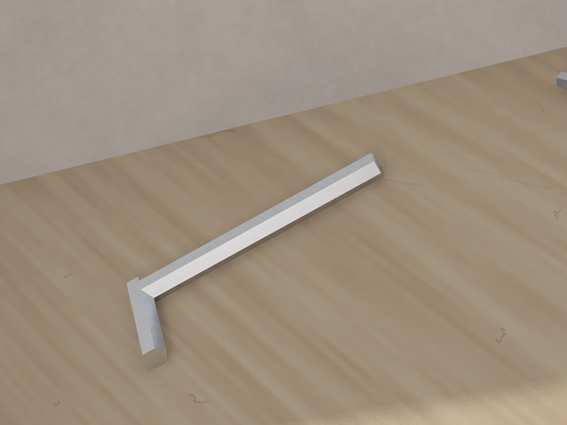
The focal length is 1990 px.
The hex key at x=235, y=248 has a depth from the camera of 562 millimeters.
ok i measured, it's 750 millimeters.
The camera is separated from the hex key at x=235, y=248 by 750 millimeters.
